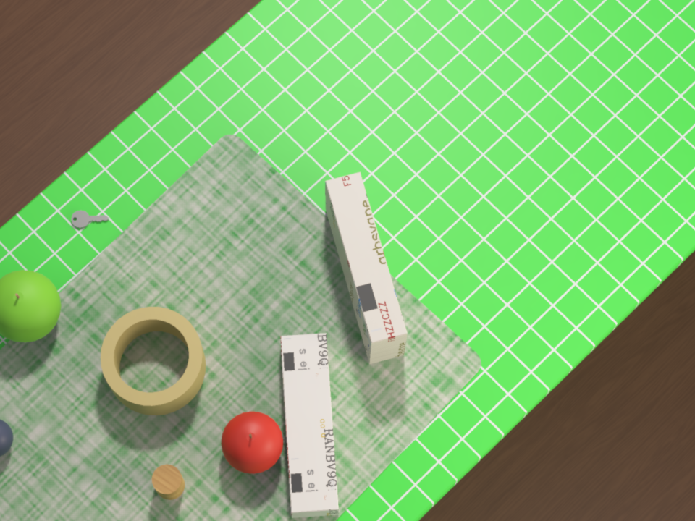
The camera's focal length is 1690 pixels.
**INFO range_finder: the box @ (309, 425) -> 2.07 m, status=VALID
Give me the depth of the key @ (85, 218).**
2.19 m

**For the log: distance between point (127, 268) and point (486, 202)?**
0.47 m

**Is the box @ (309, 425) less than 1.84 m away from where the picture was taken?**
Nope

